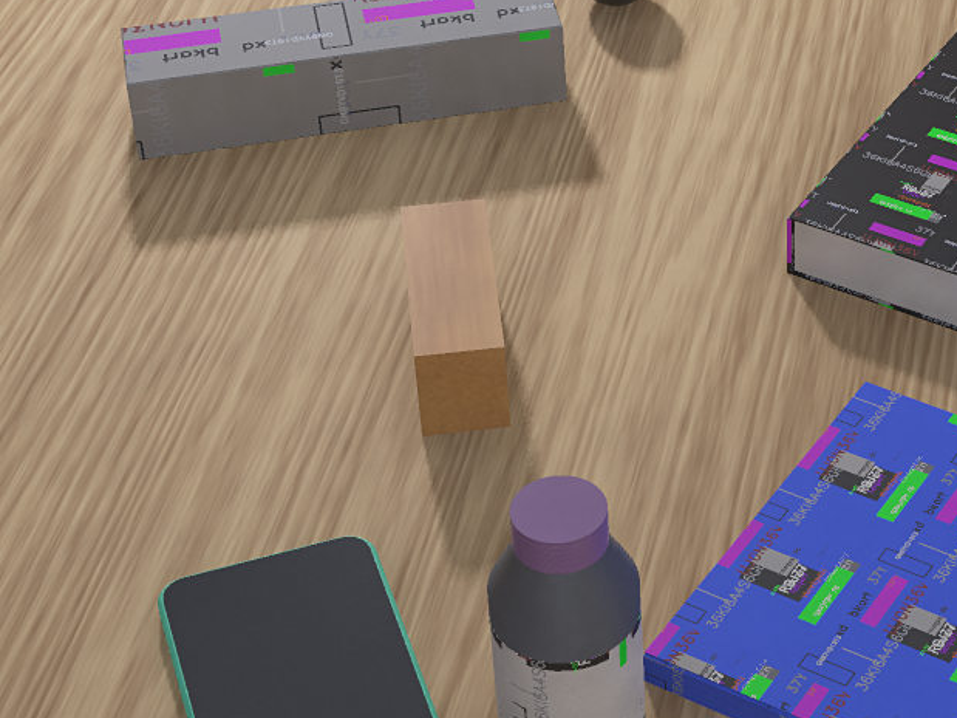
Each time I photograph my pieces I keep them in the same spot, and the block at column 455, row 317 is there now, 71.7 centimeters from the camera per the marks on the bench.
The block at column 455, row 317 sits 71.7 centimeters from the camera.
